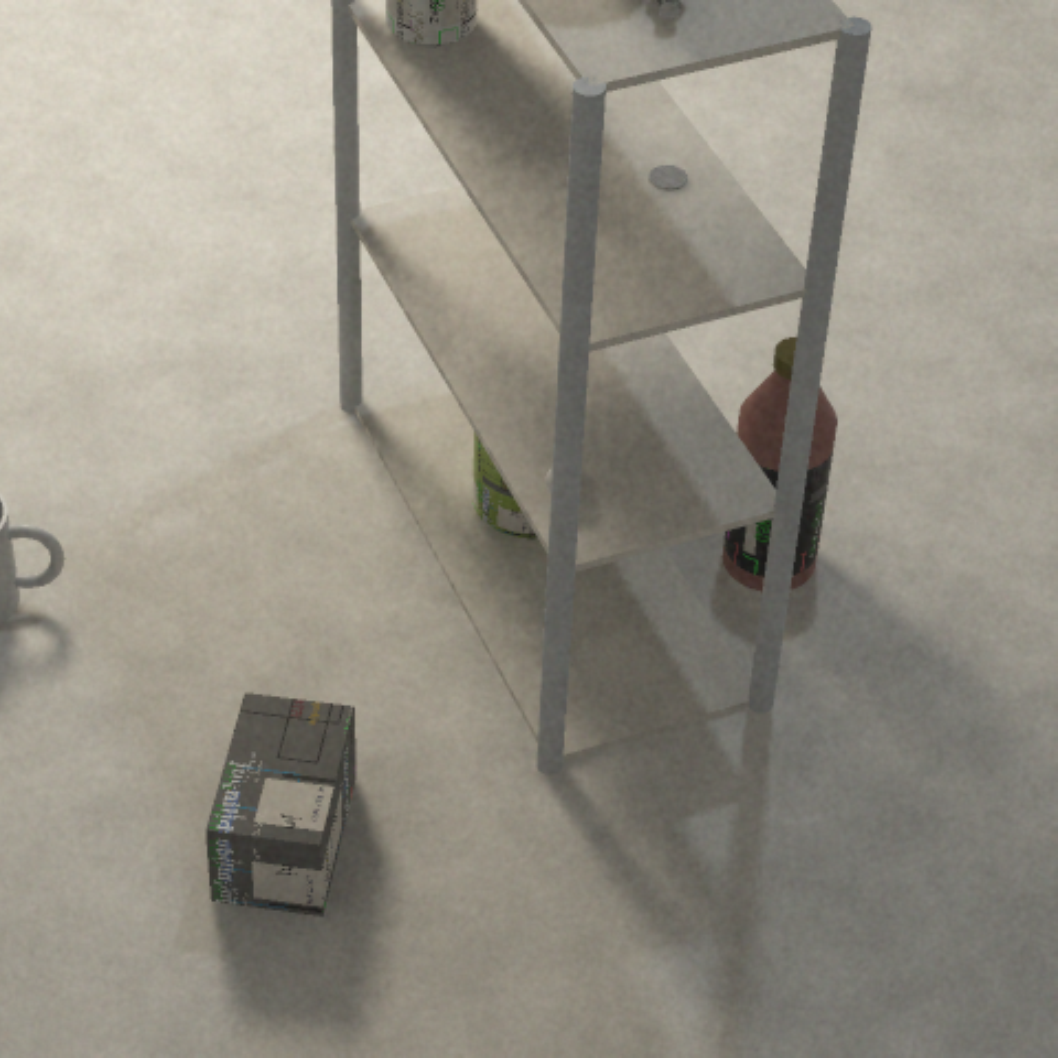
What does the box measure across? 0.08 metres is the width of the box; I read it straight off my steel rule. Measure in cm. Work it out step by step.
True size ≈ 8.0 cm (from the question)
There's nothing to calculate: the width is 8.0 cm.
